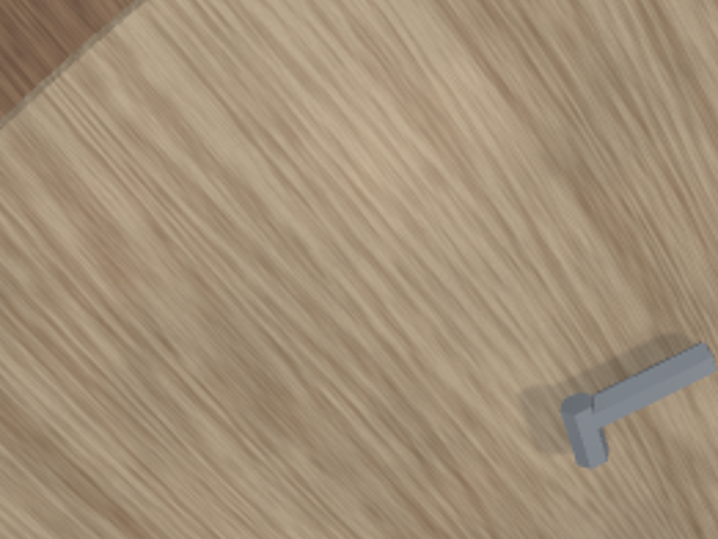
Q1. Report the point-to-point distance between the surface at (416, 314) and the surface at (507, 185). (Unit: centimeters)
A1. ~3.8 centimeters.

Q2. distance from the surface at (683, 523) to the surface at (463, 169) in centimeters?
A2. ~13.5 centimeters.

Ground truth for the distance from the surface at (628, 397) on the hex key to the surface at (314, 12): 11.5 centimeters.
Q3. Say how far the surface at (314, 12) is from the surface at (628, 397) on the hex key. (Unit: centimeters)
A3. 11.5 centimeters.

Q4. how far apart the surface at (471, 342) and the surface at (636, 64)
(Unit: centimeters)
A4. ~7.4 centimeters.

